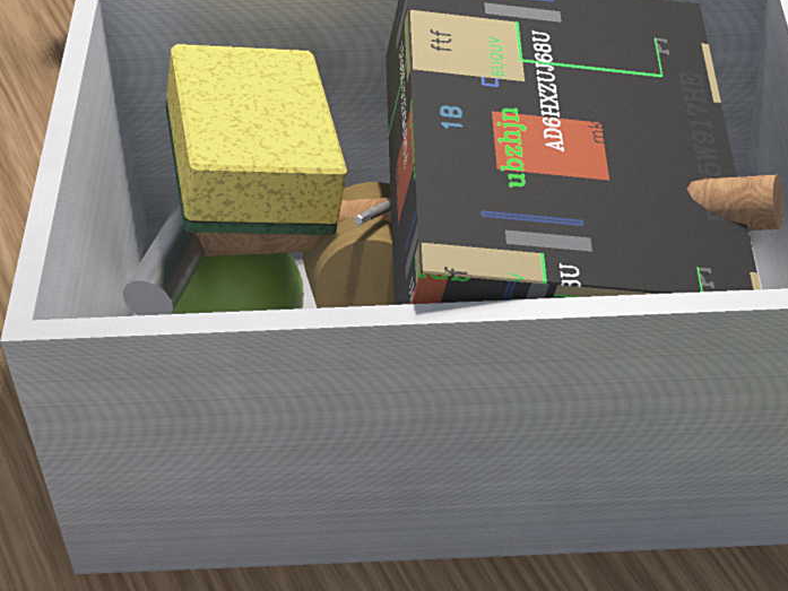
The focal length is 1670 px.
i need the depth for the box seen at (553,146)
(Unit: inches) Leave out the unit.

30.3

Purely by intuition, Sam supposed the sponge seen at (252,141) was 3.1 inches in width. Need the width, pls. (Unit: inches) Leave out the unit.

3.4

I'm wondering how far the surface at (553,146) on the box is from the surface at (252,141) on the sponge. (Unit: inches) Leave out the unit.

5.7

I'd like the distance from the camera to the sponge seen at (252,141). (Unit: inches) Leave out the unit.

31.6

